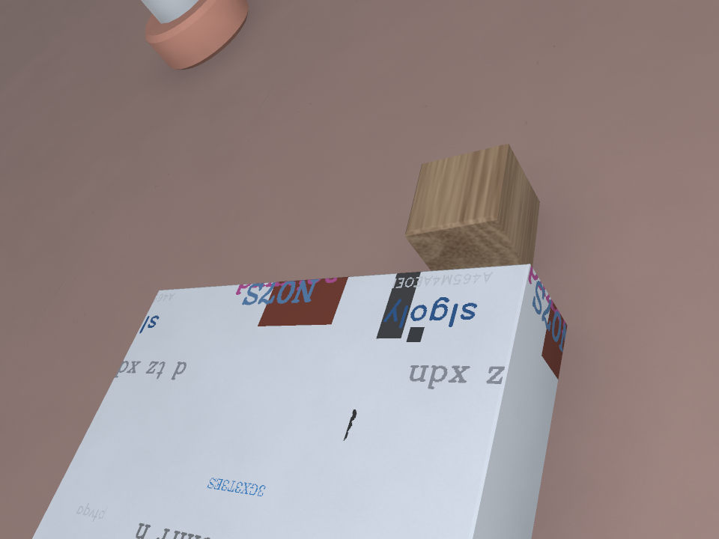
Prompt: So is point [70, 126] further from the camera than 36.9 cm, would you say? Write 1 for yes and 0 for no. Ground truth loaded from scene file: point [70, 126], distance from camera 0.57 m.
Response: 1.

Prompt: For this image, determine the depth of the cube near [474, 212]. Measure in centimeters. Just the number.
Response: 23.2

